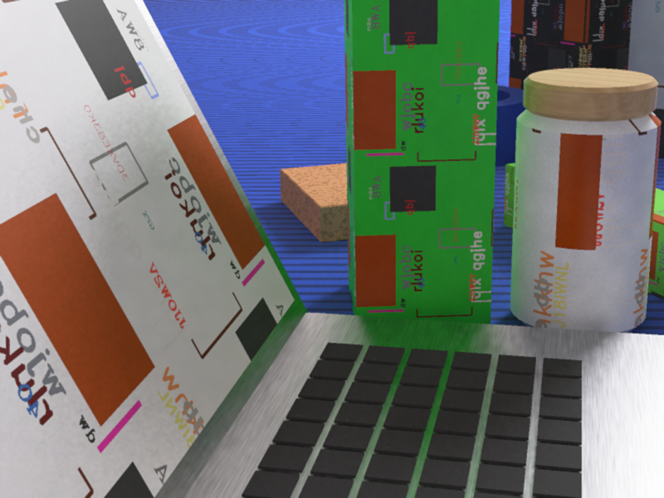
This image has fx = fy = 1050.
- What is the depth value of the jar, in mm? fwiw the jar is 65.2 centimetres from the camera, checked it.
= 652
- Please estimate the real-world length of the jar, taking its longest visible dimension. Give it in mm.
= 170
